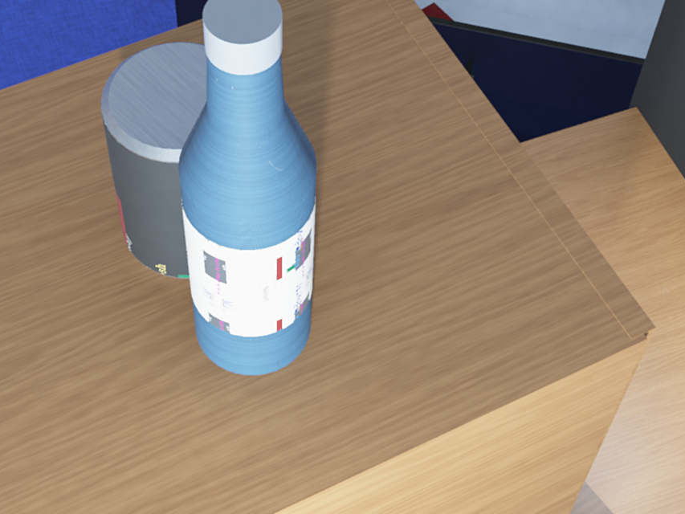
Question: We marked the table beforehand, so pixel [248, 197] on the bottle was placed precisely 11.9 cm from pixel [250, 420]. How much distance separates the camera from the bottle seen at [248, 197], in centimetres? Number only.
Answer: 44.1

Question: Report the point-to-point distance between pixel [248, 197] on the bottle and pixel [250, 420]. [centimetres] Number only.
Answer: 11.9

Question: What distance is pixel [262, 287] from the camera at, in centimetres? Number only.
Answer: 48.2

